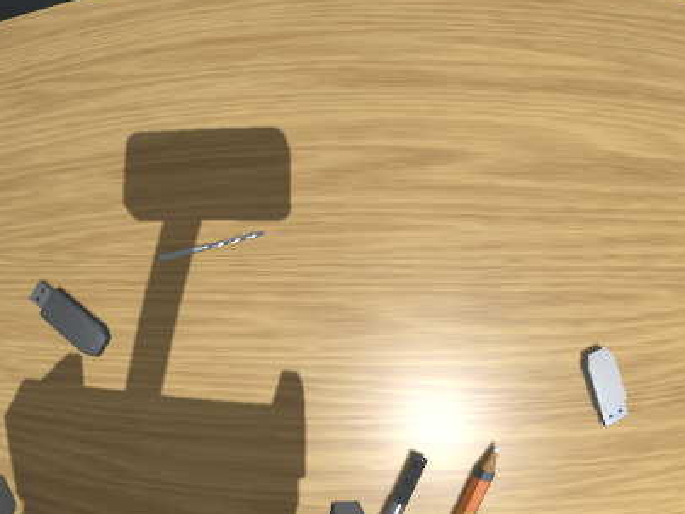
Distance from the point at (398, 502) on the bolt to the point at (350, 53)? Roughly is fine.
23 centimetres
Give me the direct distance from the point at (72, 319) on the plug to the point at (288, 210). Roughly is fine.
12 centimetres
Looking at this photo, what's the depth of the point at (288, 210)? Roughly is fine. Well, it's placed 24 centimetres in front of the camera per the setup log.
24 centimetres
